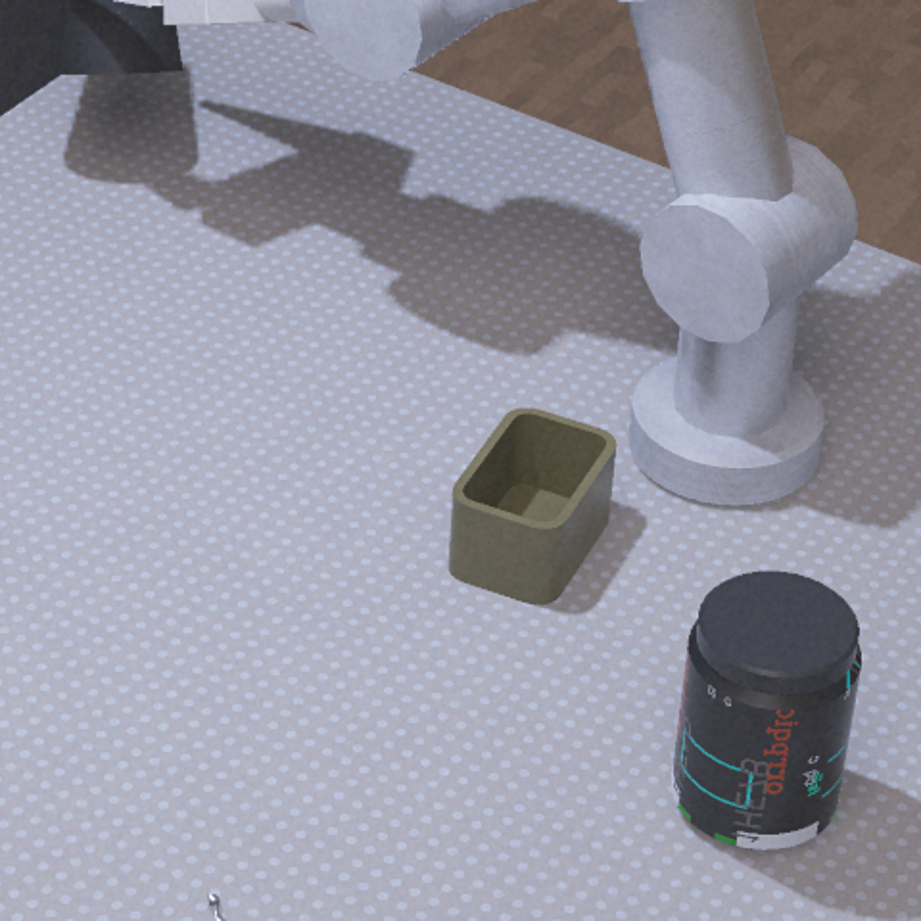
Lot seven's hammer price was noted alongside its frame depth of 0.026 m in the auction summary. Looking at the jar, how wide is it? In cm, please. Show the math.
Depth ≈ 160.1 cm
Endpoints: (682, 699), (850, 720)
Span in pixels = sqrt((850 - 682)^2 + (720 - 699)^2) = 169 px
Focal length ≈ 3250 px
Real span = depth * span in pixels / focal length = 160.1 * 169 / 3250 = 8.3 cm
